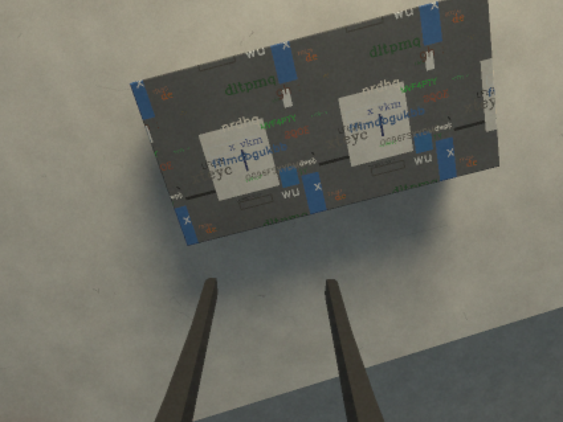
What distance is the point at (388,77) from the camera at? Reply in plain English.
Its depth is about 0.17 m.
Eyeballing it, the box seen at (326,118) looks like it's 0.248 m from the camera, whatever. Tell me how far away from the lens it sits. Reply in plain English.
That's 0.175 m.
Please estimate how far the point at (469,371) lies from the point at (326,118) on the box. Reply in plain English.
Somewhere around 1.248 m.
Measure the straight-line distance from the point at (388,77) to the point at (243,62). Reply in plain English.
My estimate is 0.08 m.
